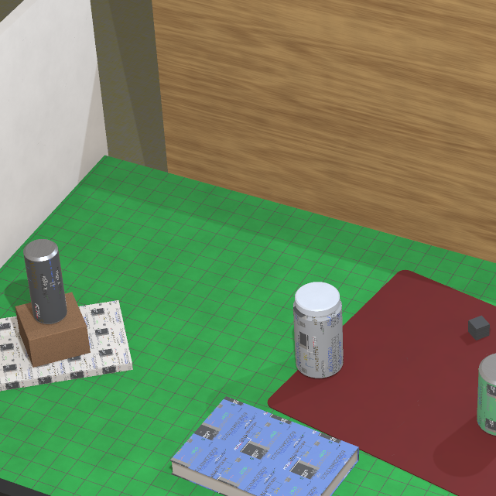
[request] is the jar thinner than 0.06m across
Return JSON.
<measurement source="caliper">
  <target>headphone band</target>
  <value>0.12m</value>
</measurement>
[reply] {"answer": false}
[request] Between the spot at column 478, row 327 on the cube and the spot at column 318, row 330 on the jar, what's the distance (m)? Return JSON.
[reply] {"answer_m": 0.28}
